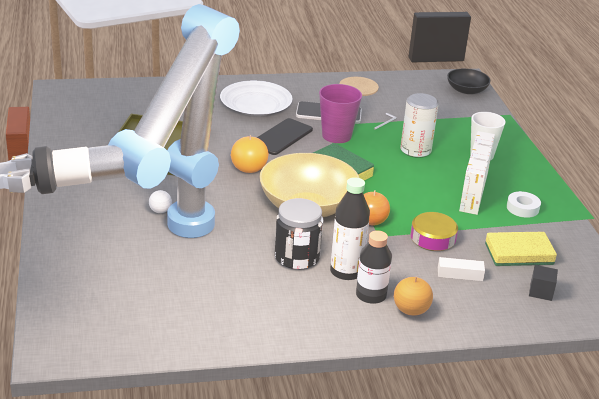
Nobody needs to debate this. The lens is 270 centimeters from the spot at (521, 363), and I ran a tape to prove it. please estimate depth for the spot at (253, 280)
177 centimeters
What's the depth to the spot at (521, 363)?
270 centimeters
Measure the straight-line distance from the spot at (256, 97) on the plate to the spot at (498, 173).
57 centimeters
